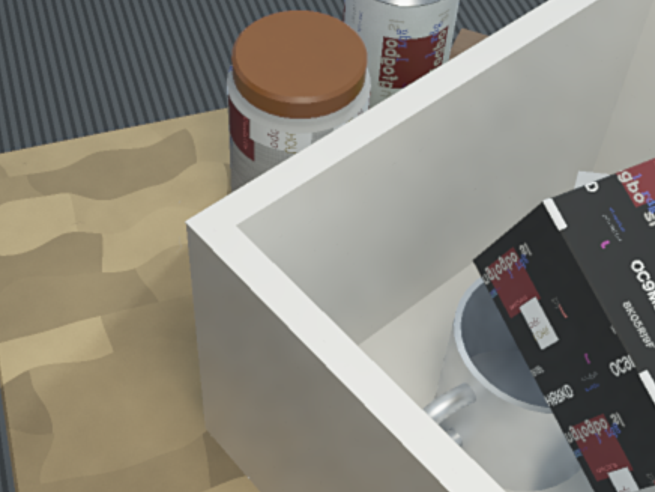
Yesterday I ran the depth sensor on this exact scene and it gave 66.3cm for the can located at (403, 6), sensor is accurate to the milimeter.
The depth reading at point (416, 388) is 64.6cm.
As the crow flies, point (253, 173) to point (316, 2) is 150.2cm.
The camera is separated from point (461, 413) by 58.2cm.
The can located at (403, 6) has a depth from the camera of 66.3cm.
